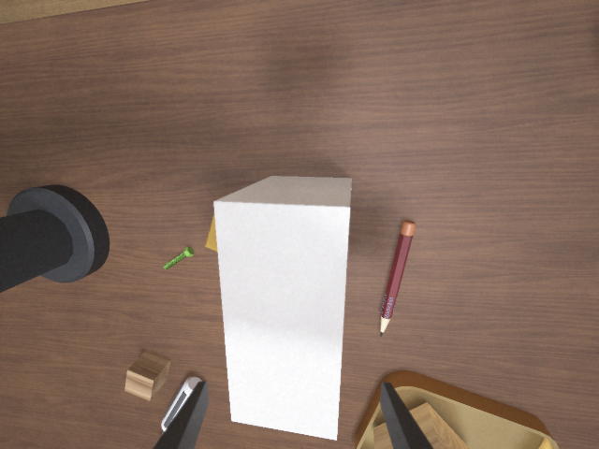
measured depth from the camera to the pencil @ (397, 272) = 217 millimetres.
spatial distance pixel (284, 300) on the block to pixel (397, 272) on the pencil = 112 millimetres.
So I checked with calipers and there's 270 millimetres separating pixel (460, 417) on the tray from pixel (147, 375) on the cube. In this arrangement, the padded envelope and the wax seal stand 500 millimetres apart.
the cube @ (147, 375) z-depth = 258 millimetres.
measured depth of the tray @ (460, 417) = 236 millimetres.
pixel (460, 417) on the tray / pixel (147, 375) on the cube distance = 270 millimetres.
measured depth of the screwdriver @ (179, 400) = 266 millimetres.
